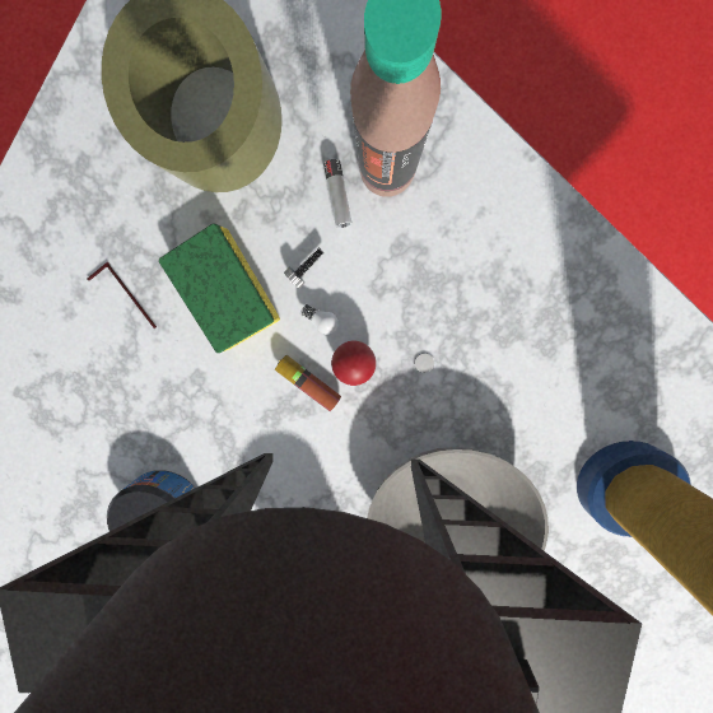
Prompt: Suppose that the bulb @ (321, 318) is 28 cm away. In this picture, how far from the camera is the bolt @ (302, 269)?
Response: 27.8 cm

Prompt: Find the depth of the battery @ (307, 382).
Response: 29.2 cm

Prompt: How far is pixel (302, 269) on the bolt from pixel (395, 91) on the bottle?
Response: 15.3 cm

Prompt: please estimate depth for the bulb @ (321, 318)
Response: 28 cm

